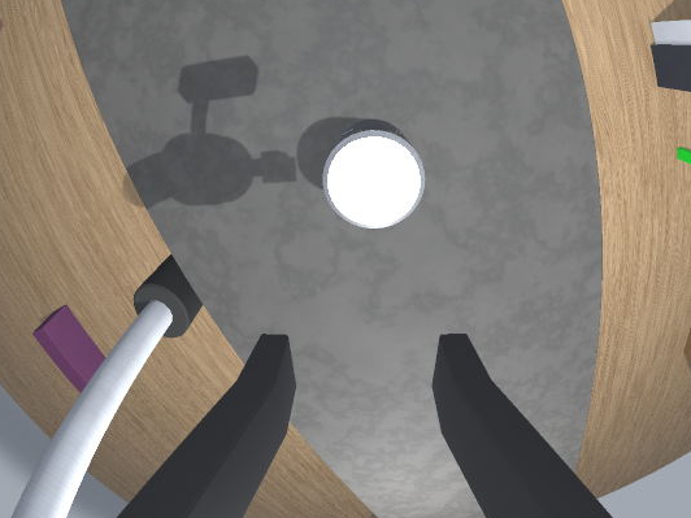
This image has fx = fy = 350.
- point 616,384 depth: 1.77 m
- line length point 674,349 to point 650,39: 2 m
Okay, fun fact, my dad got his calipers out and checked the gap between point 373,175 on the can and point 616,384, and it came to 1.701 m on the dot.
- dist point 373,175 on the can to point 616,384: 1.701 m
